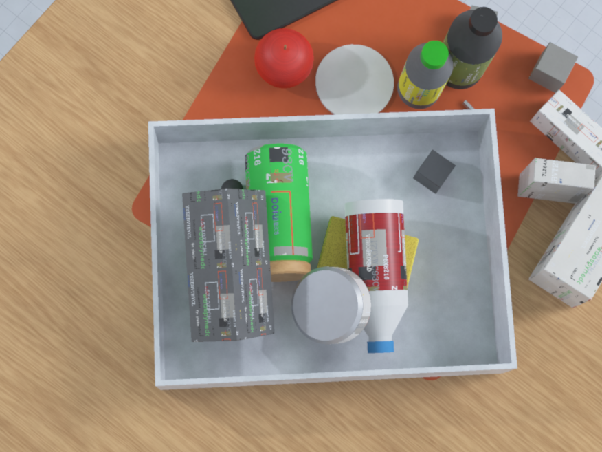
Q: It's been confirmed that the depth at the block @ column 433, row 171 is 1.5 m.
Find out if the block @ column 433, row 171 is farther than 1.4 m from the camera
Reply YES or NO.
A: YES.
